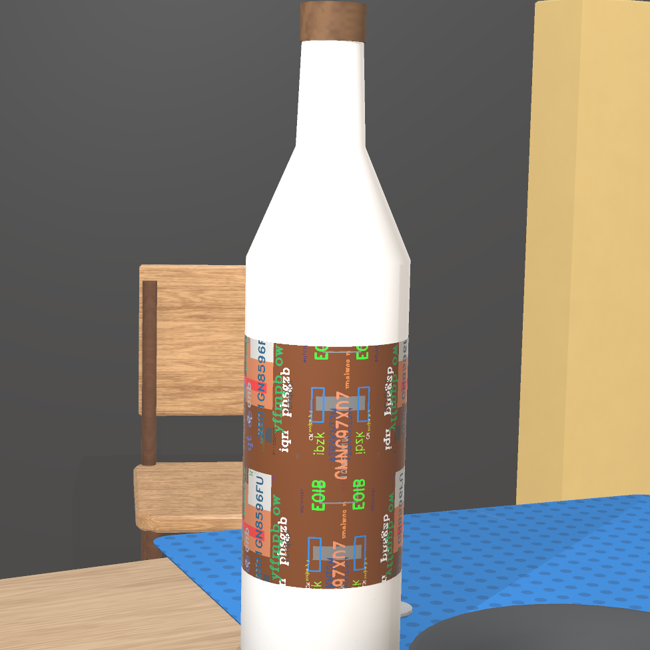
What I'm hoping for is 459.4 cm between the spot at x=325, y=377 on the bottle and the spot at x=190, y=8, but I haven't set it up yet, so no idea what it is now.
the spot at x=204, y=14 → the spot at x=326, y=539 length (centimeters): 242
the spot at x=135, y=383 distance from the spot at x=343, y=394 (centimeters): 241.6
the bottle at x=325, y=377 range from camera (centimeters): 65.4
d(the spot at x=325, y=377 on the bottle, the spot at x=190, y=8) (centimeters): 240.9
